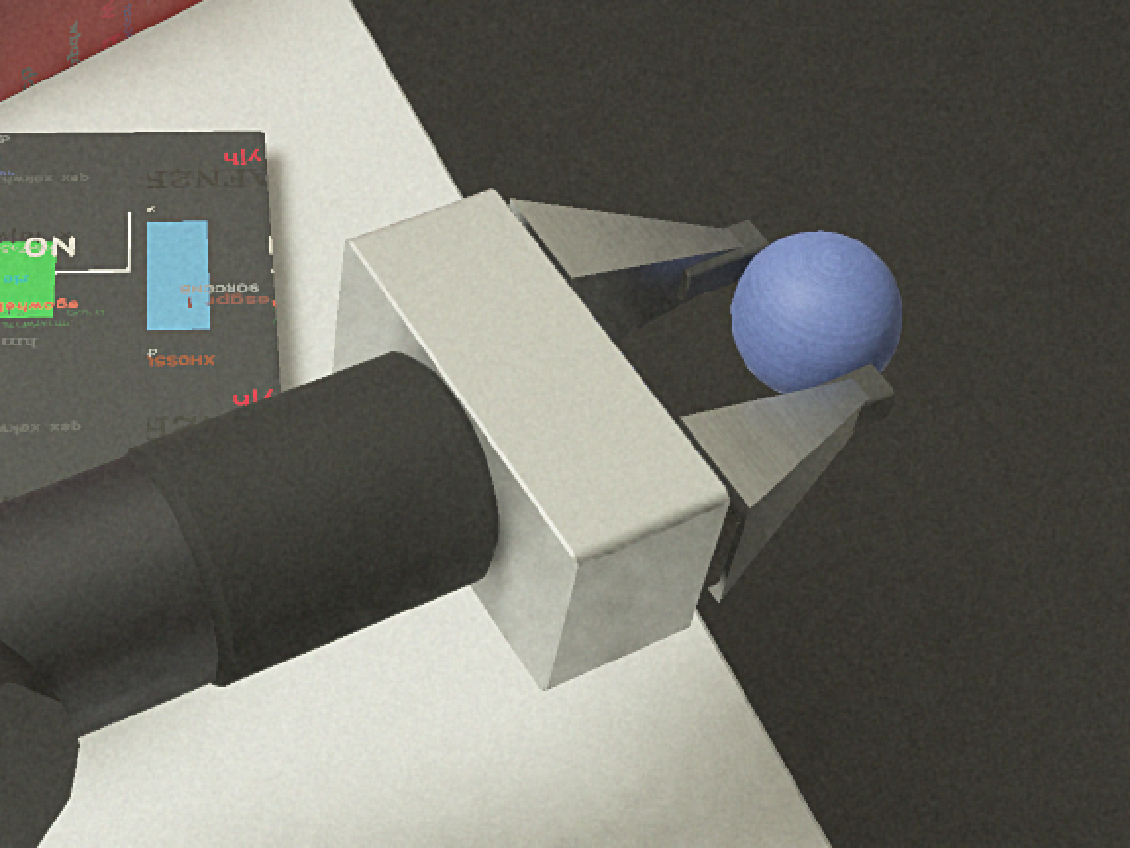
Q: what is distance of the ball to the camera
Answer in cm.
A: 54.7 centimeters
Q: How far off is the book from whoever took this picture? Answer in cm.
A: 80.3 centimeters
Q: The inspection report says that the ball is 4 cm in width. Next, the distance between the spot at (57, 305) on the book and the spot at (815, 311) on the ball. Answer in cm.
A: 34.5 centimeters
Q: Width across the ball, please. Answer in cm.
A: 4 centimeters
